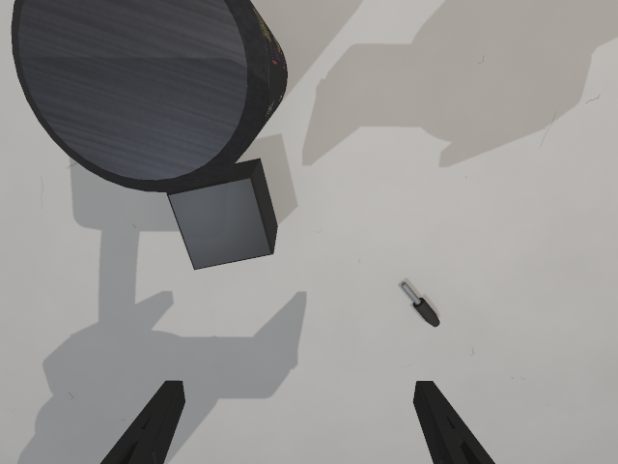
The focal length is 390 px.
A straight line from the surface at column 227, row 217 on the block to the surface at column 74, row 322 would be 0.152 meters long.
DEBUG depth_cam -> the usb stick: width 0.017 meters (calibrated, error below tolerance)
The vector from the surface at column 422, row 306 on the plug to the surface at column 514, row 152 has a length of 0.107 meters.
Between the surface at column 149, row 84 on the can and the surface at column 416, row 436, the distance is 0.317 meters.
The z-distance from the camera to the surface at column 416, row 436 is 0.303 meters.
